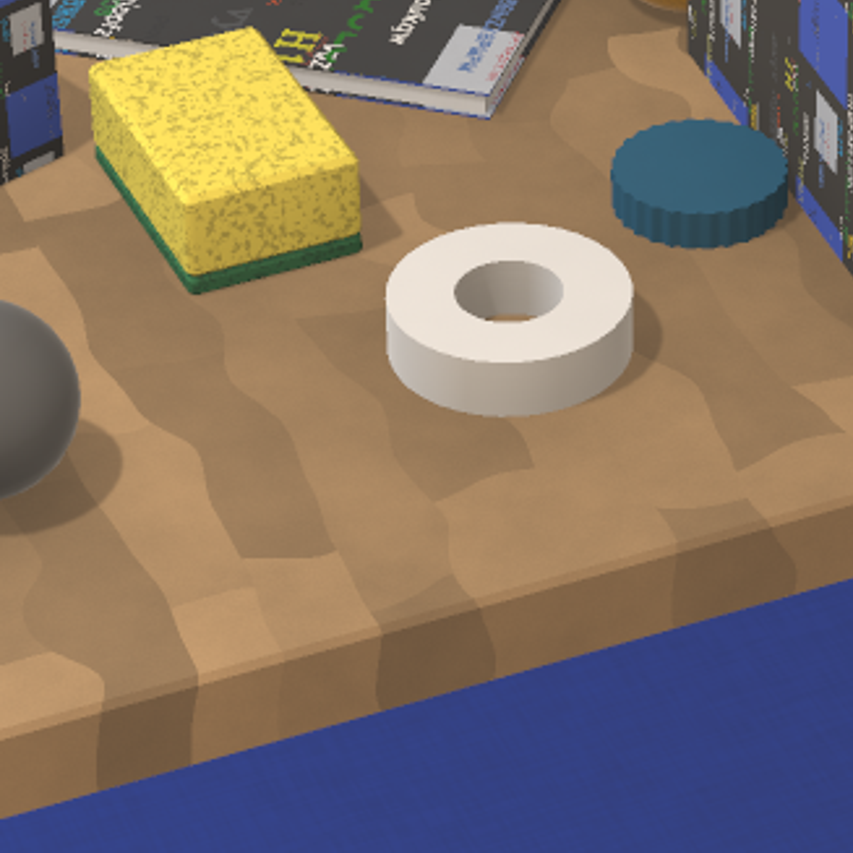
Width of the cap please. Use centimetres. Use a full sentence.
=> Measured across, the cap comes to 5 centimeters.
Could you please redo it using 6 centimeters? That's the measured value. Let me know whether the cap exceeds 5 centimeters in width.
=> yes
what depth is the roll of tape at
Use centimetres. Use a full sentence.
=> The roll of tape has a depth from the camera of 146 centimeters.
